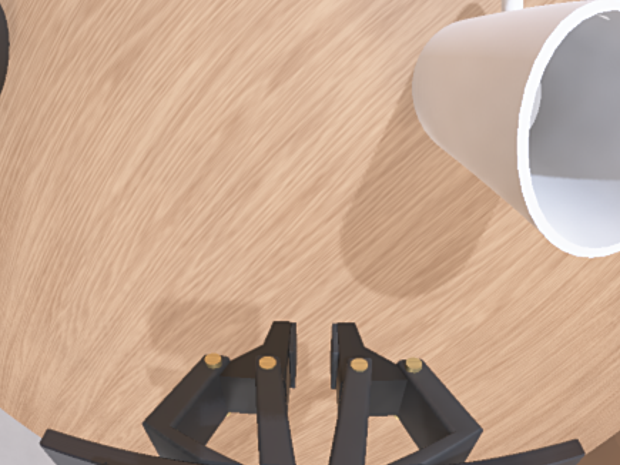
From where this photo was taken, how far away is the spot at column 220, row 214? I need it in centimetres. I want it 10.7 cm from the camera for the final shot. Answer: 19.5 cm
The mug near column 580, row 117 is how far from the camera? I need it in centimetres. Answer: 12.6 cm
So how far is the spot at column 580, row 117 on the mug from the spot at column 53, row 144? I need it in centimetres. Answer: 27.4 cm
